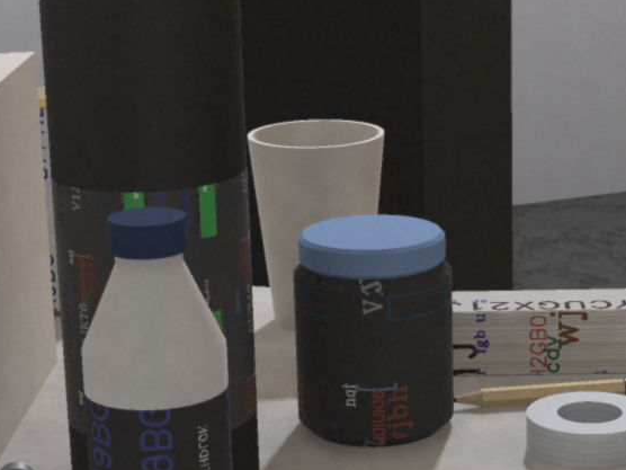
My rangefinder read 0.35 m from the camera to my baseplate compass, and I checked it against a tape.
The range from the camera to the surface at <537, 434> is 0.984 m.
